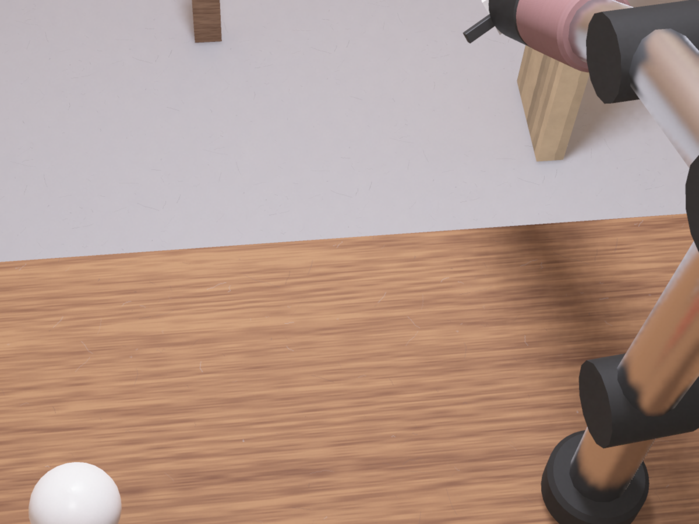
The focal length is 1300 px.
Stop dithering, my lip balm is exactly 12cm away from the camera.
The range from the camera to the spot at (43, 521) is 92cm.
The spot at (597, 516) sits 97cm from the camera.
